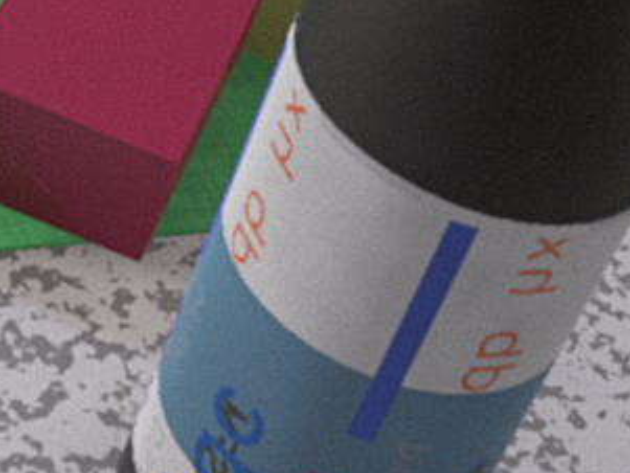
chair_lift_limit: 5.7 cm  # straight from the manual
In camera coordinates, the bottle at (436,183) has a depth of 35.9 cm.
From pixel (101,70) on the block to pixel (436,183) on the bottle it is 15.9 cm.
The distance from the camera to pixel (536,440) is 50.4 cm.
